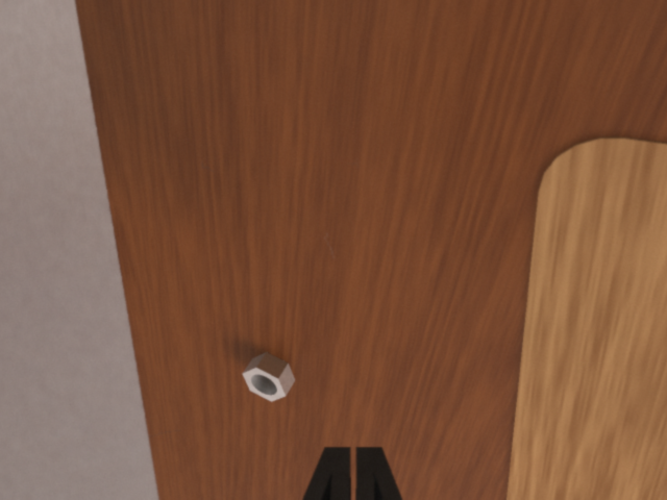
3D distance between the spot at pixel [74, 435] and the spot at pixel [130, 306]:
223 centimetres
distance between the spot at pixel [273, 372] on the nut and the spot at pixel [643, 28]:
14 centimetres
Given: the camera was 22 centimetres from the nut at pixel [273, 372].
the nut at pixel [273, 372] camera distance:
22 centimetres
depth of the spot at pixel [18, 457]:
265 centimetres
